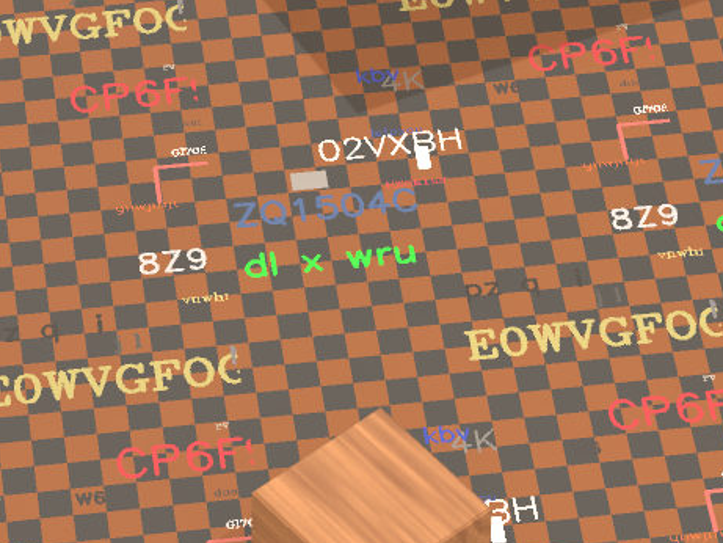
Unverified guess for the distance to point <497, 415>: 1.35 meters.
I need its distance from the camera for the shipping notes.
Approximately 1.39 meters
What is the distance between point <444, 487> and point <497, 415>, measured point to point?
Approximately 0.09 meters
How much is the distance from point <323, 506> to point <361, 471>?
Approximately 0.02 meters
